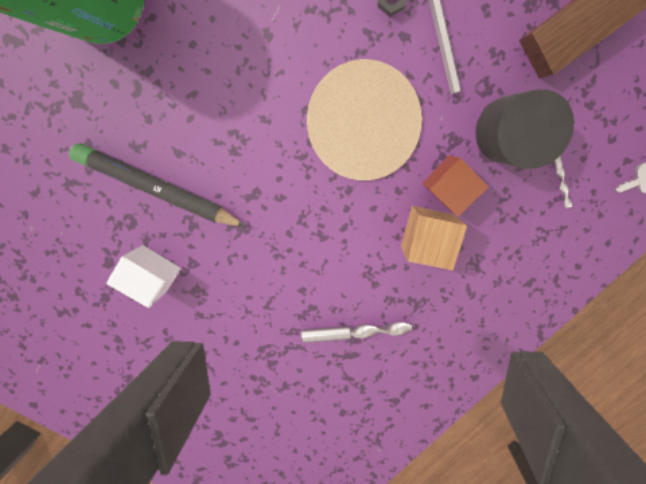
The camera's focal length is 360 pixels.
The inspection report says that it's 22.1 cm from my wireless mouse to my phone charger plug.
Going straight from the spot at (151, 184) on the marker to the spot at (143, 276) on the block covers 7.2 cm.
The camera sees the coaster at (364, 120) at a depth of 27.5 cm.
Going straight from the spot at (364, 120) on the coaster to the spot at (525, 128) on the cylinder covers 11.5 cm.
